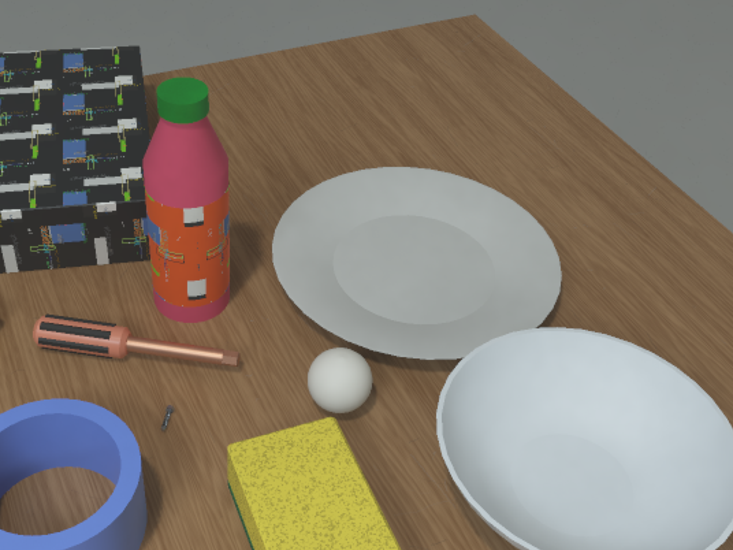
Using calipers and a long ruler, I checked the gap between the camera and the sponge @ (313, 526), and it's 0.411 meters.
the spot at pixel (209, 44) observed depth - 2.188 meters.
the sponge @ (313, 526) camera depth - 0.411 meters.
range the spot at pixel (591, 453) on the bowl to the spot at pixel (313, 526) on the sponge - 0.155 meters.
